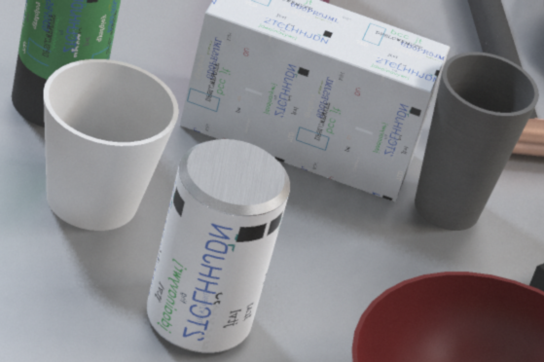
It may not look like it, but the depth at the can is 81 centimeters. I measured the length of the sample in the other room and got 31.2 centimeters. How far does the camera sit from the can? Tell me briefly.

Relative to the camera, the can sits at a depth of 81 centimeters.

